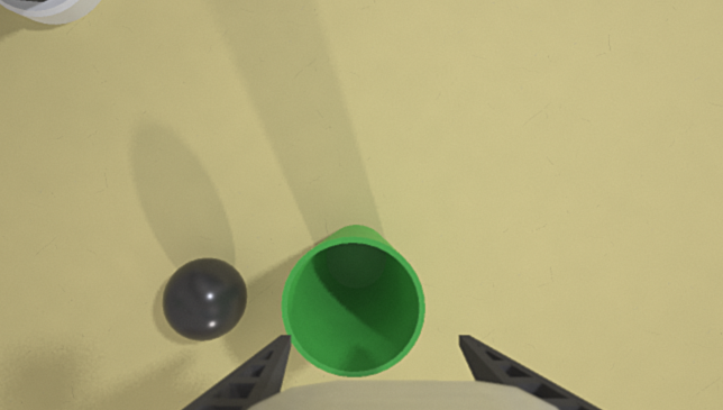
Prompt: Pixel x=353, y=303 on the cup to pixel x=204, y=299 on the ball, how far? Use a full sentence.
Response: The Euclidean distance from pixel x=353, y=303 on the cup to pixel x=204, y=299 on the ball measures 97 millimeters.

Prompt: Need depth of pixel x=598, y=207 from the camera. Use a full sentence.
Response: Pixel x=598, y=207 has a depth from the camera of 326 millimeters.

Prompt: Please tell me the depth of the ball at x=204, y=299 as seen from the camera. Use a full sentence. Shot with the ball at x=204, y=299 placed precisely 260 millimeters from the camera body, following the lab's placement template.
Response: The camera is separated from the ball at x=204, y=299 by 260 millimeters.

